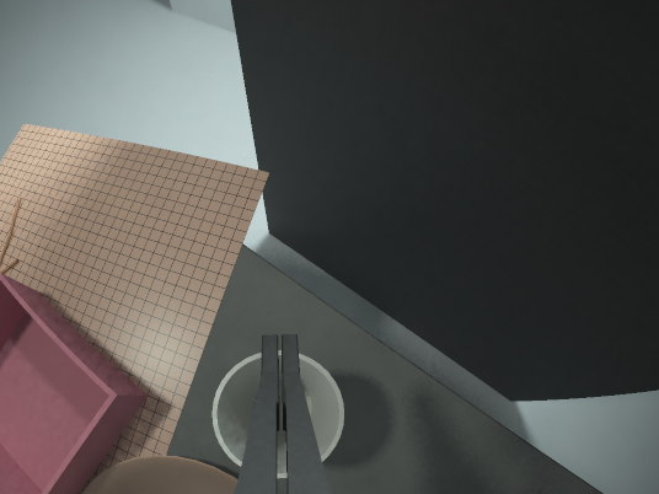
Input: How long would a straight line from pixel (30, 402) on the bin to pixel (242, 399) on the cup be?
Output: 23.5 centimeters.
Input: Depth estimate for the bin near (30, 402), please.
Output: 28.4 centimeters.
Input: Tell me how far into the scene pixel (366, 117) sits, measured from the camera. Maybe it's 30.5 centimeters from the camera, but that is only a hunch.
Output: 50.4 centimeters.
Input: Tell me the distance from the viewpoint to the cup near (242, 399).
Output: 27.2 centimeters.
